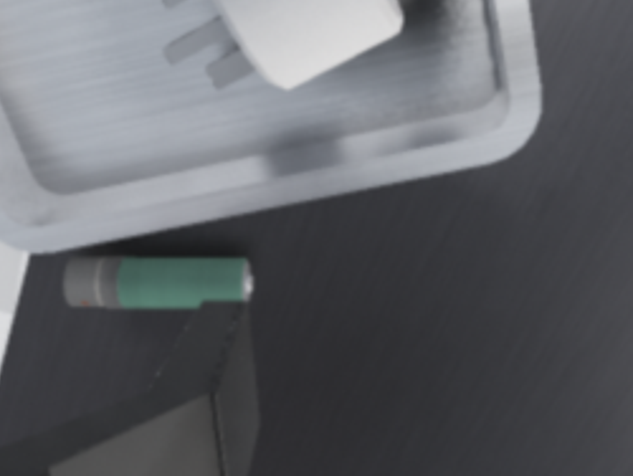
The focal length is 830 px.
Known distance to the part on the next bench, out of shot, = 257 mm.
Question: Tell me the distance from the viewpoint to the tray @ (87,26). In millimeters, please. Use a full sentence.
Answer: The camera sees the tray @ (87,26) at a depth of 219 mm.

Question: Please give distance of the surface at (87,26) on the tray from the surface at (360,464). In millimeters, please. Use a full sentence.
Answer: Between the surface at (87,26) on the tray and the surface at (360,464), the distance is 160 mm.

